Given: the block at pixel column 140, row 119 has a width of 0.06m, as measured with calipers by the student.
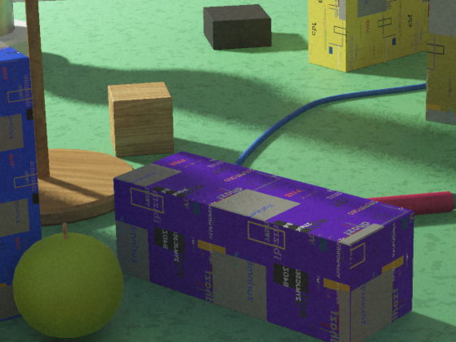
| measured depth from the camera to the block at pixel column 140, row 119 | 1.34m |
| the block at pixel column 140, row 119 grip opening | 0.06m |
